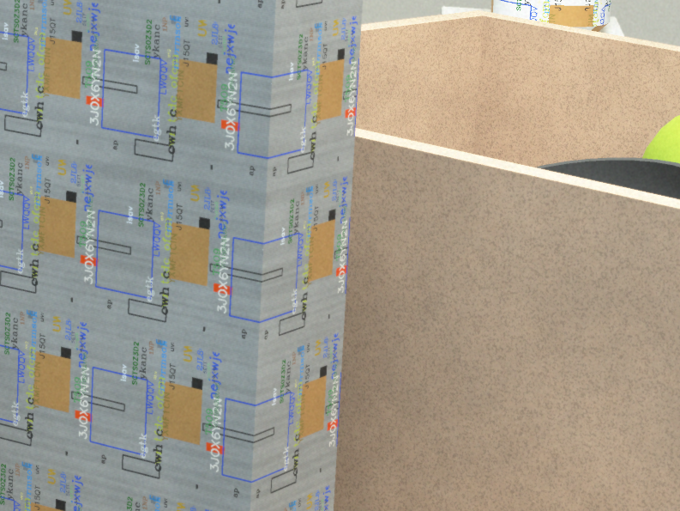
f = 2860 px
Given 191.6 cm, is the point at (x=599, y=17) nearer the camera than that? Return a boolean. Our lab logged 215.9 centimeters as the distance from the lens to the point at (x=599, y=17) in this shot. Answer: false
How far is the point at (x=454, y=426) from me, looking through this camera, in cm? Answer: 137.3 cm
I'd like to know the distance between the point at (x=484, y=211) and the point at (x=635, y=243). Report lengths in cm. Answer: 8.7 cm
